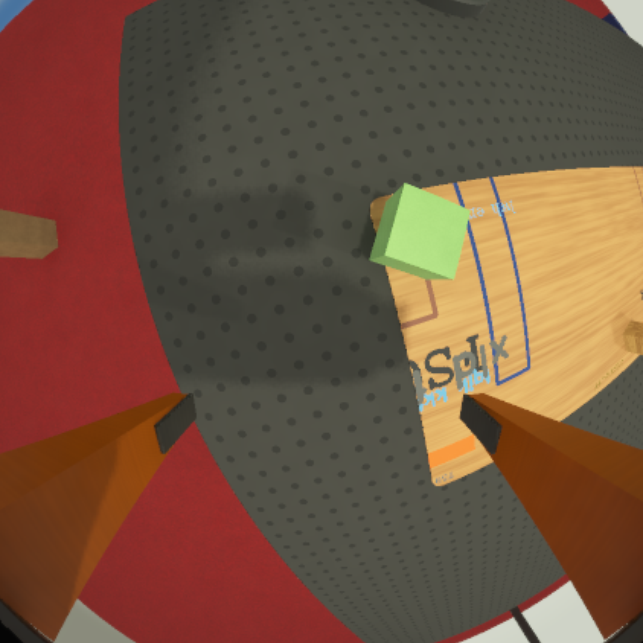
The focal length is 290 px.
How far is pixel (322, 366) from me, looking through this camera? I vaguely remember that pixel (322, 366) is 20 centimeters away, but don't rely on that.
approximately 16.1 centimeters

